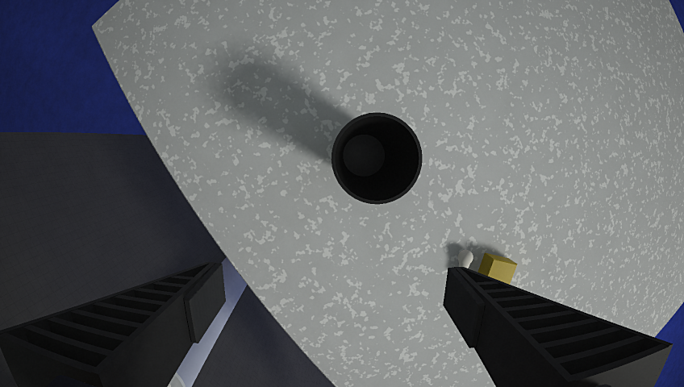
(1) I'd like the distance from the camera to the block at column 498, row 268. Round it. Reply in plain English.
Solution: Roughly 38cm.
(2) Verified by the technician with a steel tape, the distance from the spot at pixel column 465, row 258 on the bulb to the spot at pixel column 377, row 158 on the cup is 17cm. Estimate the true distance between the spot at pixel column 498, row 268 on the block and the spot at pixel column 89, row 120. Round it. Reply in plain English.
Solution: 173cm
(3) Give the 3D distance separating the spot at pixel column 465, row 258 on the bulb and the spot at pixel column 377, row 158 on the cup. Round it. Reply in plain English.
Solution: Straight line: 17cm.
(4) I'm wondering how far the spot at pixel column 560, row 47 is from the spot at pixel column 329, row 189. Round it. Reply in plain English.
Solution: It comes to 40cm.
